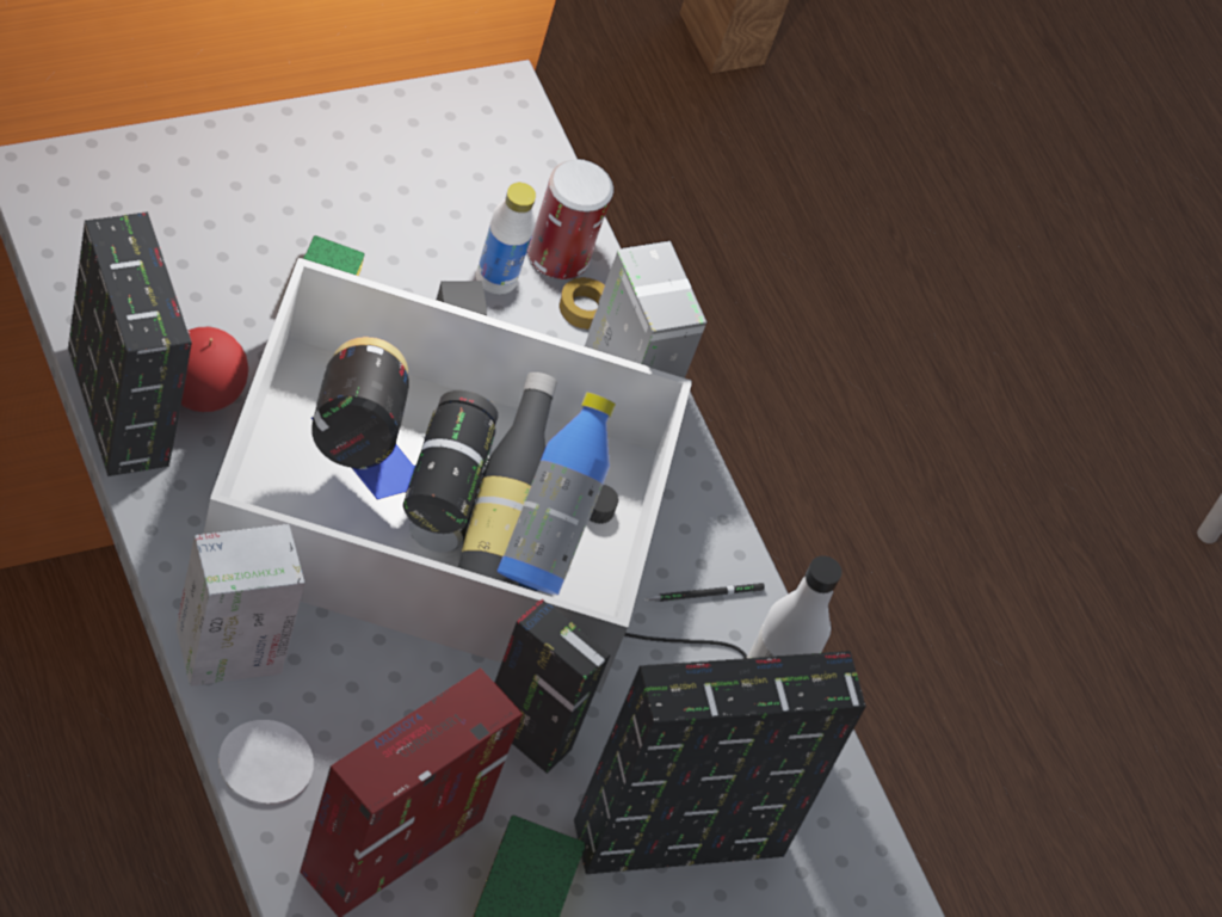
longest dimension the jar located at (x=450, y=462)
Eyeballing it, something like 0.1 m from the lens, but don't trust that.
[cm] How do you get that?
Depth ≈ 304.0 cm
Edge pixels: (428, 531), (474, 393)
Span in pixels = √((474 - 428)² + (531 - 393)²) = 145 px
Focal length ≈ 3210 px
Actual span = depth × span in pixels / focal length = 304.0 × 145 / 3210 = 13.7 cm
